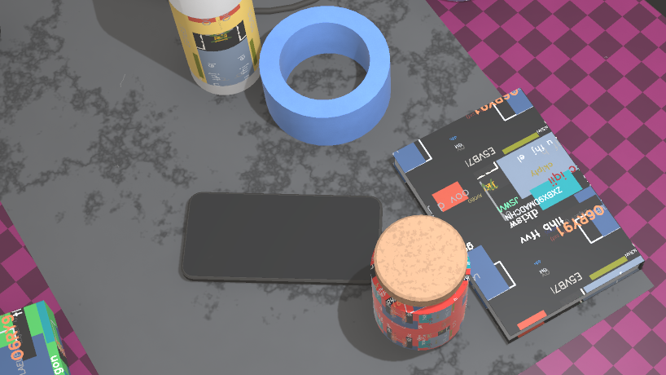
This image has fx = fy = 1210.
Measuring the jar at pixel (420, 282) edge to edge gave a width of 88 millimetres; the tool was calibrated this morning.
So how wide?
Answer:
88 millimetres.
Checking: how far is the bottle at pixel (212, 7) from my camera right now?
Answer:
1169 millimetres.
